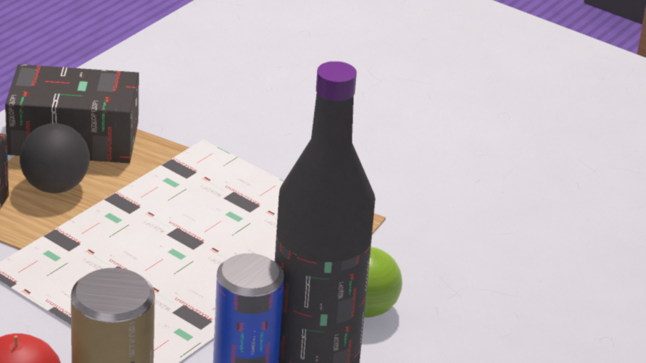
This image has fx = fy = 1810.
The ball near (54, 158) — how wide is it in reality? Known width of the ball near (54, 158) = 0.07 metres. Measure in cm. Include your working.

Actual size = 7.0 cm (your figure)
Answer: 7.0 cm
